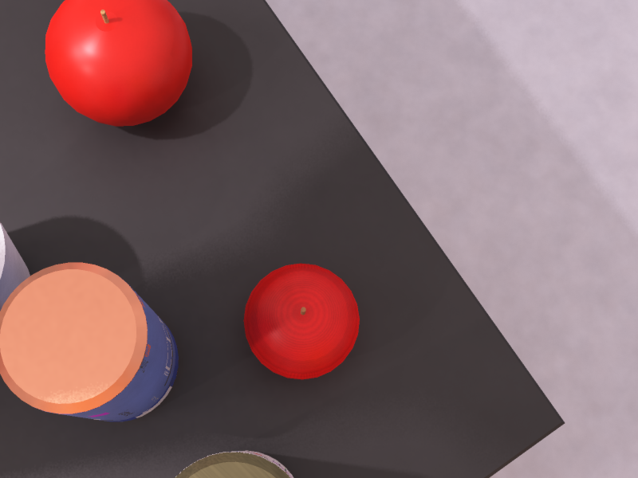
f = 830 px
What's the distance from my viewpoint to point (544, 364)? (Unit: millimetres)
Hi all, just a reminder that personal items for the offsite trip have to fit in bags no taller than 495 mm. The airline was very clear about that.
1183 mm
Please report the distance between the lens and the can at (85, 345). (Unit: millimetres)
357 mm
